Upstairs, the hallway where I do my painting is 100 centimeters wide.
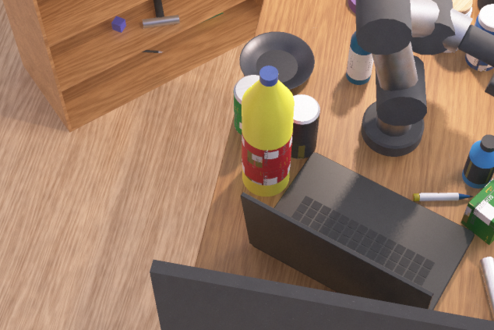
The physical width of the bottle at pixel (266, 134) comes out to 9 centimeters.
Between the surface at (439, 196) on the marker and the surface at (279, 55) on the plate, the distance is 44 centimeters.
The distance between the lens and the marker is 178 centimeters.
